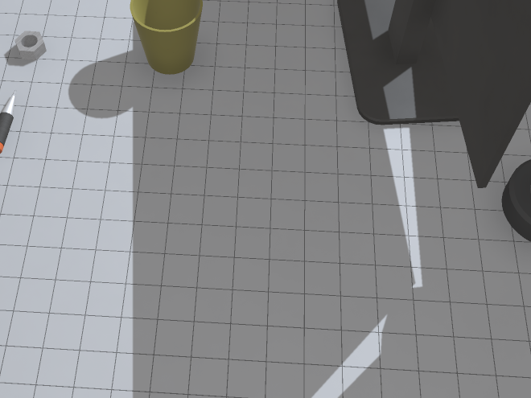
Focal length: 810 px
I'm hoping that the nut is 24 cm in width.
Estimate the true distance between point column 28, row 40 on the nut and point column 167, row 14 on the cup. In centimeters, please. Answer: 17.9 cm.
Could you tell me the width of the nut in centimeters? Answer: 3.1 cm.
